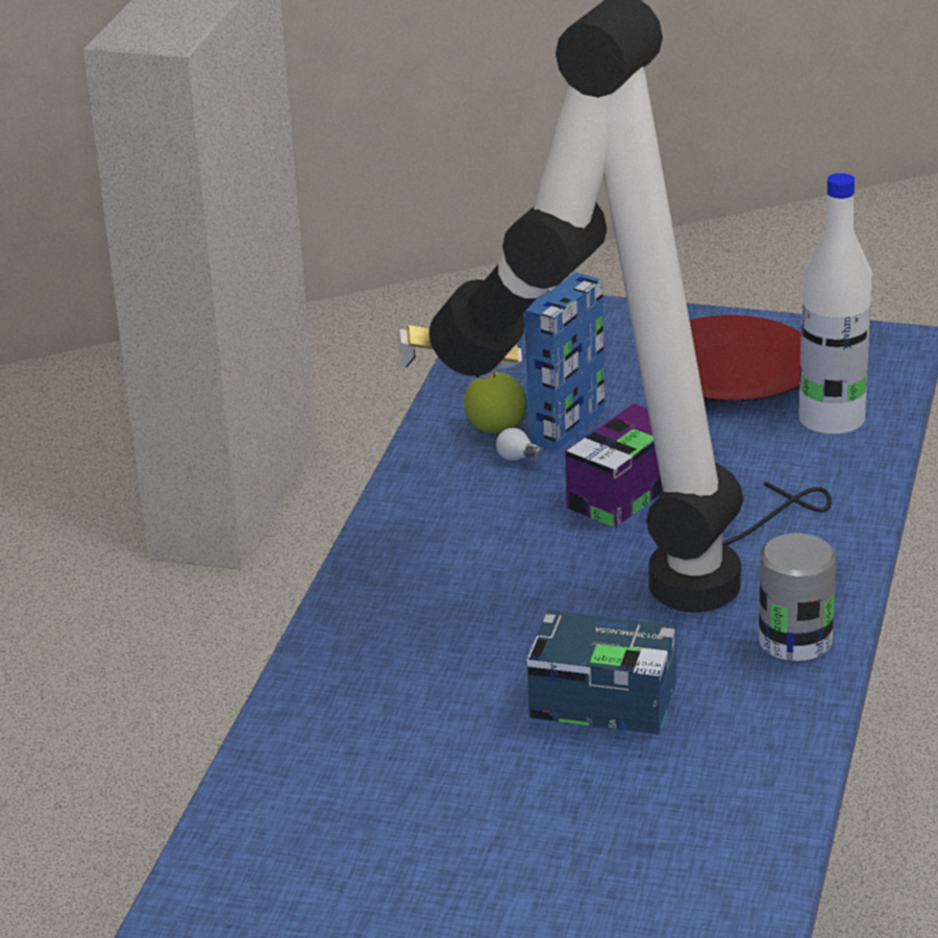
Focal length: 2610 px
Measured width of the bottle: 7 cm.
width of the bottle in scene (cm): 7
